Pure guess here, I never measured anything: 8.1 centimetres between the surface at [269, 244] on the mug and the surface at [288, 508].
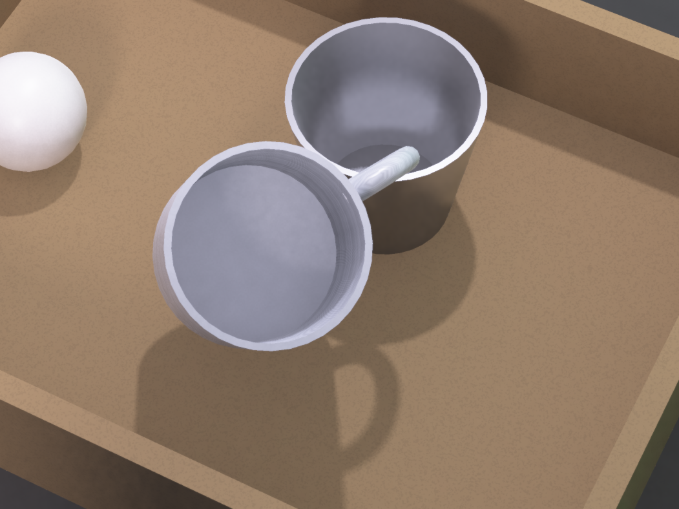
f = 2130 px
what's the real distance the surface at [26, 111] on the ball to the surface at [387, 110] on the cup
17 centimetres

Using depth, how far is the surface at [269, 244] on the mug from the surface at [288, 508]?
13.3 centimetres

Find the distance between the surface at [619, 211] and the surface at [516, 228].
5 centimetres

